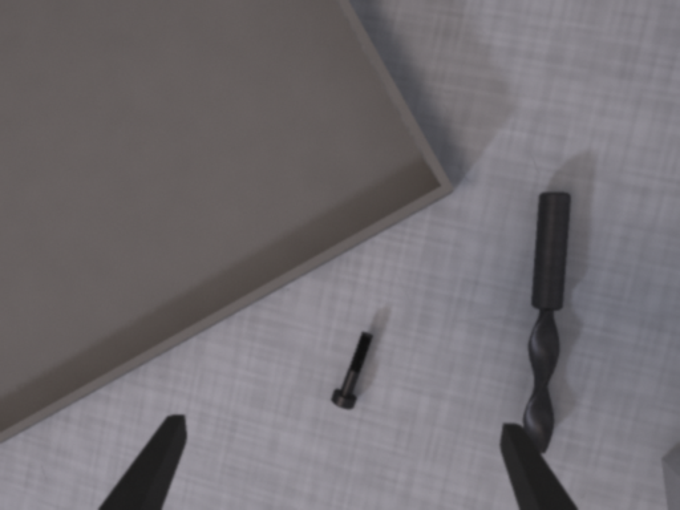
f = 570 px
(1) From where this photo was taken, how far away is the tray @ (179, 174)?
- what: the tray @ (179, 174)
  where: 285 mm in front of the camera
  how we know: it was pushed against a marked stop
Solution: That's 285 mm.
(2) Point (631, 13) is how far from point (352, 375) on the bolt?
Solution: It comes to 206 mm.
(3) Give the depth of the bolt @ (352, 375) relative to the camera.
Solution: The depth is 269 mm.
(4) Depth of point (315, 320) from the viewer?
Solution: That's 281 mm.
